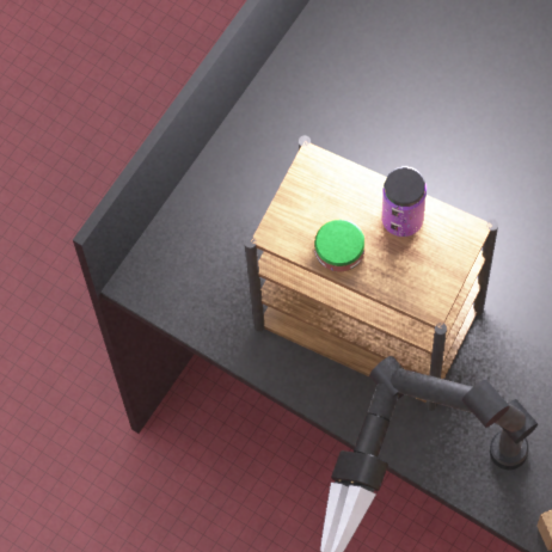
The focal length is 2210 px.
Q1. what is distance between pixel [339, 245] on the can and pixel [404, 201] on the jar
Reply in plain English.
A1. I'd say 0.15 m.

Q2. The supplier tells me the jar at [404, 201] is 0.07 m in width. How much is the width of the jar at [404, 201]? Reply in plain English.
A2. 0.07 m

